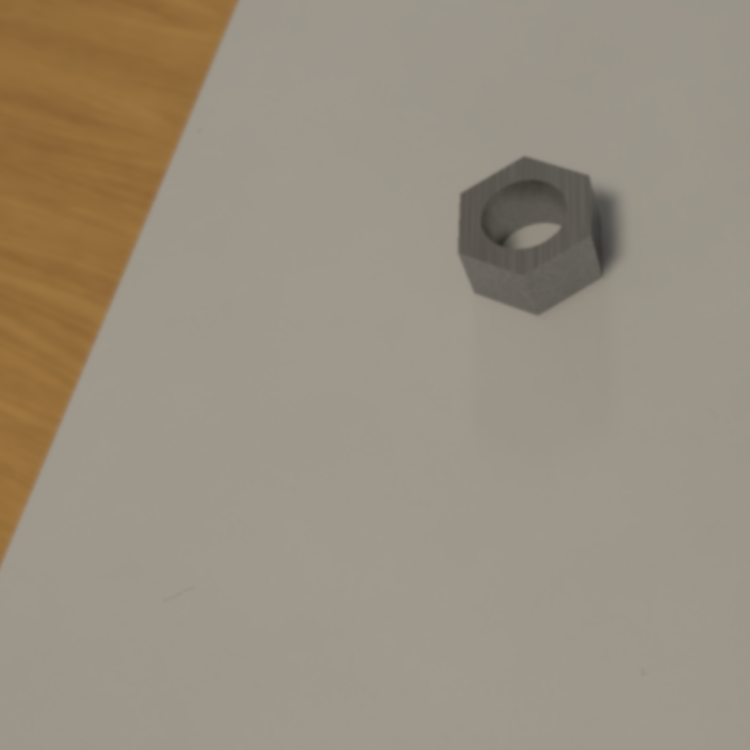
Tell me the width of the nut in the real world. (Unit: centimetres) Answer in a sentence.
It measures about 2 centimeters.
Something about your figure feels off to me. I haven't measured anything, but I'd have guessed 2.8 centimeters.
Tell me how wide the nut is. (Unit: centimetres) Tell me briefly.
The nut: about 2 centimeters.
